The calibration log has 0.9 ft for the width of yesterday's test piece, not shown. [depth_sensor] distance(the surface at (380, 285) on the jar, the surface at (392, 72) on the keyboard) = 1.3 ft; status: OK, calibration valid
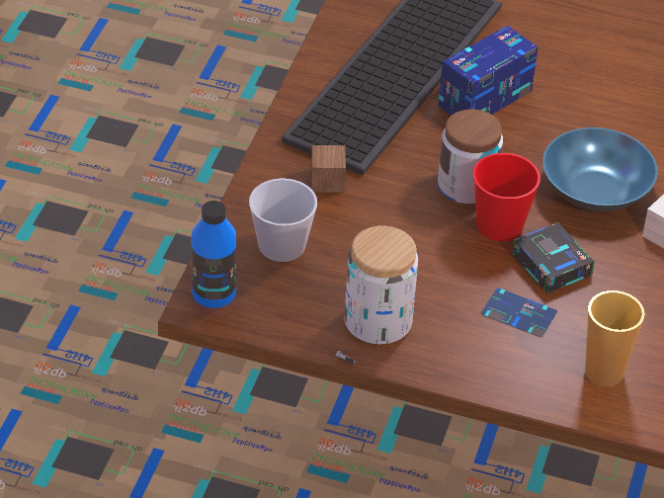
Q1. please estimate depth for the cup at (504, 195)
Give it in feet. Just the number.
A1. 6.8

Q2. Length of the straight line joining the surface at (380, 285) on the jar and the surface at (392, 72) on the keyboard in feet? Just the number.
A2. 1.3

